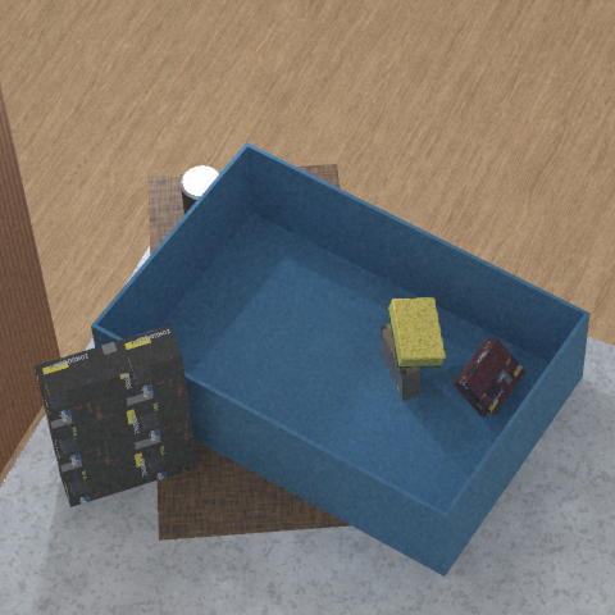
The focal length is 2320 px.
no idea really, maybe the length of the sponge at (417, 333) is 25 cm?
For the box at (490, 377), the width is 8 cm.
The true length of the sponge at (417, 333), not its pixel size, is 11 cm.
